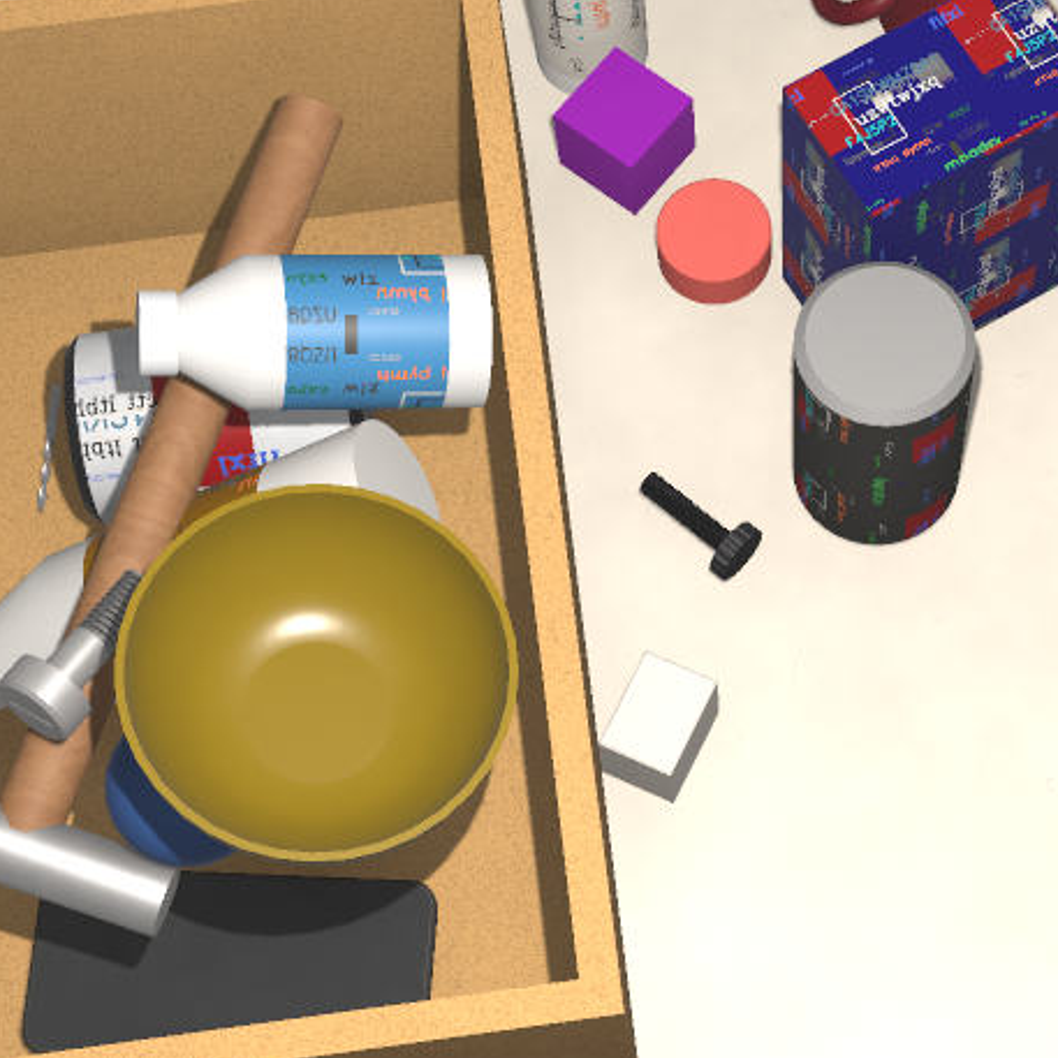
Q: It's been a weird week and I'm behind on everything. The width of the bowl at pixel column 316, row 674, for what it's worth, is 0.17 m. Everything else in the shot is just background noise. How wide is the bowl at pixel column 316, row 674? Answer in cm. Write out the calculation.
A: Actual size = 17.0 cm (your figure)
Answer: 17.0 cm
